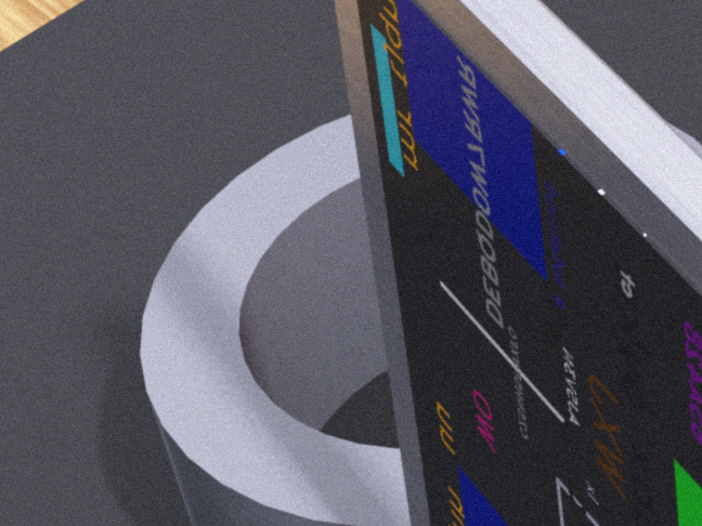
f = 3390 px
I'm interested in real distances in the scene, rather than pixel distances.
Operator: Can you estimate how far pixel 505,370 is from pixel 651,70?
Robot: 26.3 cm
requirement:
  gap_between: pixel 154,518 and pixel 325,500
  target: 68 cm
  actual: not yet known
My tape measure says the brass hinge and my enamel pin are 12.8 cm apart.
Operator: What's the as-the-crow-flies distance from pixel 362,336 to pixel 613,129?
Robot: 26 cm
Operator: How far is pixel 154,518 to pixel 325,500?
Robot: 8 cm
